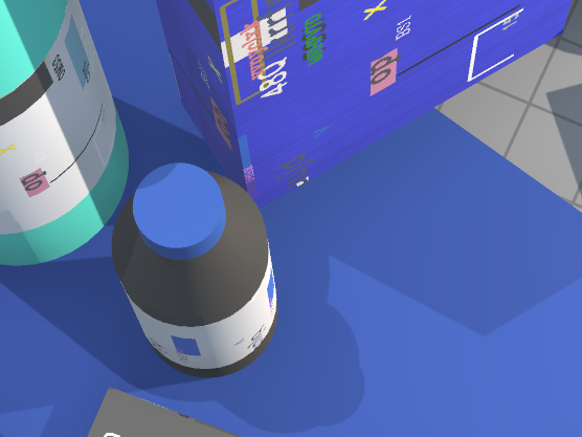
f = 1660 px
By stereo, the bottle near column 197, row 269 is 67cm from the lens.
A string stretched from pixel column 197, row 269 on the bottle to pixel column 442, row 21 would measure 16cm.
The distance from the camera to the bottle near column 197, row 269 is 67cm.
